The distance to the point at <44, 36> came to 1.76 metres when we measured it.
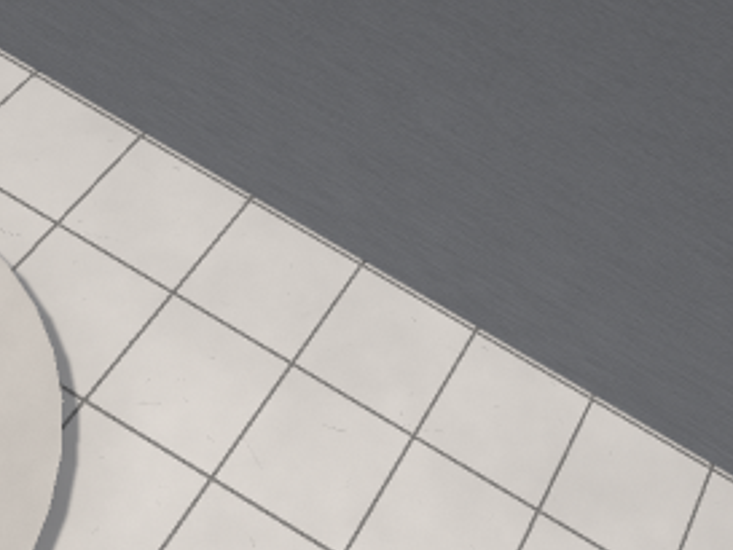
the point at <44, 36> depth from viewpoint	1.76 metres
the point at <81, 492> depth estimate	0.46 metres
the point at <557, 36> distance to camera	1.98 metres
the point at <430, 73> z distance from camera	1.87 metres
